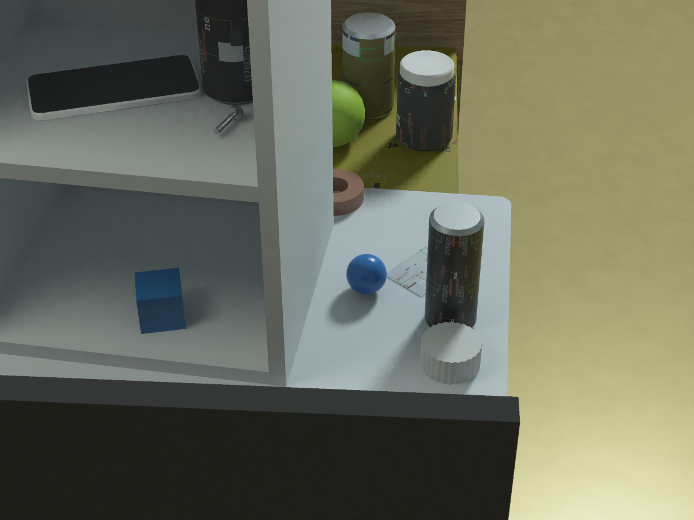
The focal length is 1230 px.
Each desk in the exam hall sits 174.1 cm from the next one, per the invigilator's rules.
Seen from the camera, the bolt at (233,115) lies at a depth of 111.6 cm.
